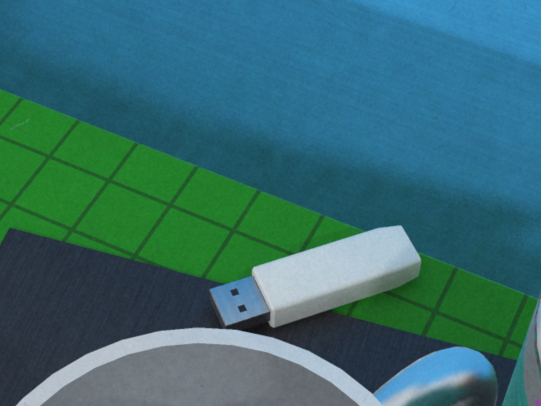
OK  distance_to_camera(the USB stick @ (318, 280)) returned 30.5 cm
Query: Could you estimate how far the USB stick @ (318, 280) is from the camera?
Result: That's 30.5 cm.
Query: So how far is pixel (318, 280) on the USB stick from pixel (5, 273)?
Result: 8.2 cm
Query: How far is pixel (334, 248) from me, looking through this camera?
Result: It's 31.1 cm away.
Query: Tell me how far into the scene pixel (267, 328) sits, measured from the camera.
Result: It's 30.7 cm away.
